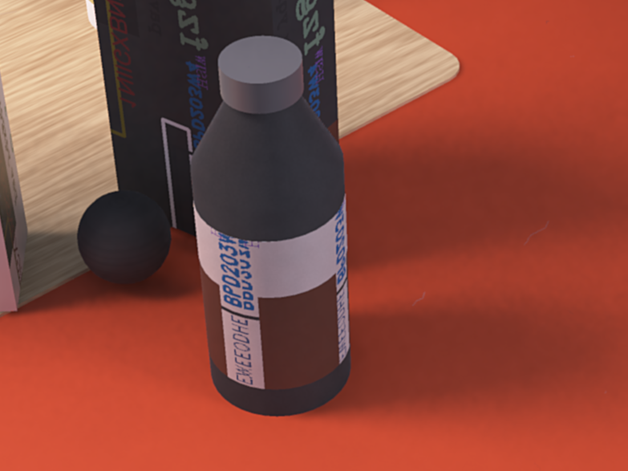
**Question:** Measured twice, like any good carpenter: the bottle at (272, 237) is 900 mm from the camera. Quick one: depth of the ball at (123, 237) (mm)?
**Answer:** approximately 1024 mm

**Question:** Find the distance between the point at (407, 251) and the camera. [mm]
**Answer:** approximately 1075 mm

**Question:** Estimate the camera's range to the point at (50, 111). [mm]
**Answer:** approximately 1190 mm

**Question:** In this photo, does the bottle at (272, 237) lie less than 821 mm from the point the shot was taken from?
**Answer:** no

